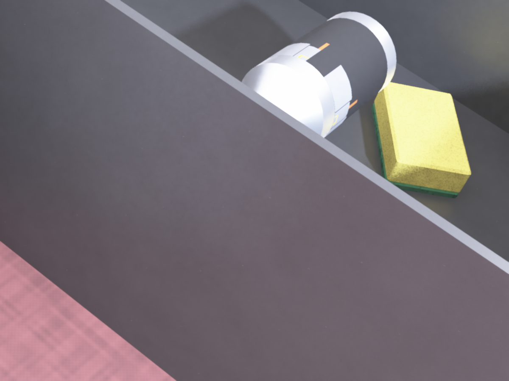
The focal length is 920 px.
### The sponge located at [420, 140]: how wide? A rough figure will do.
7 centimeters

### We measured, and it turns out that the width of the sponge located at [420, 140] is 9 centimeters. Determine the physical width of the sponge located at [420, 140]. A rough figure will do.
9 centimeters

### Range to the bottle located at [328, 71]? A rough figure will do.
83 centimeters

